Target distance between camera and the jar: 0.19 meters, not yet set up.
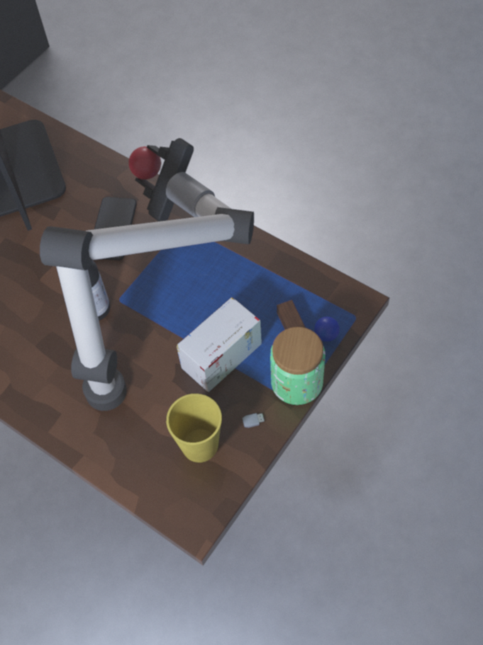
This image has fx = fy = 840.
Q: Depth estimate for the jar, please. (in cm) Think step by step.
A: Real span: about 8.4 cm
Edges: (270, 365), (324, 365)
Apparent span = 324 - 270 = 54 px
Depth = focal length * real span / apparent span = 840 * 8.4 / 54 = 130.7 cm
